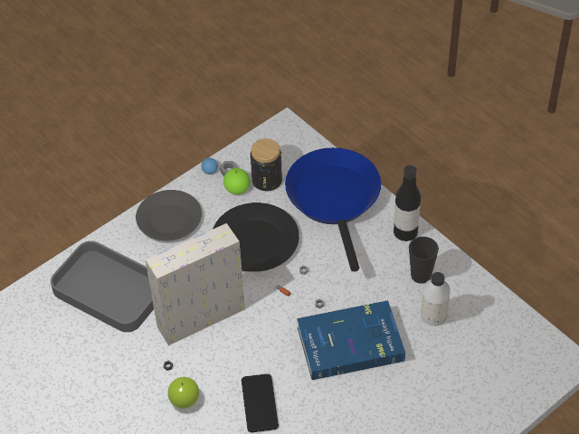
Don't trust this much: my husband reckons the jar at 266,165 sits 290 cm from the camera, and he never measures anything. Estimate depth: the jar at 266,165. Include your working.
Physical span ≈ 13.3 cm
Opposite edges: (266, 138), (266, 190)
Span in the image = 190 - 138 = 52 px
Focal length ≈ 1320 px
Distance = focal length * physical span / span in the image = 1320 * 13.3 / 52 = 337.6 cm
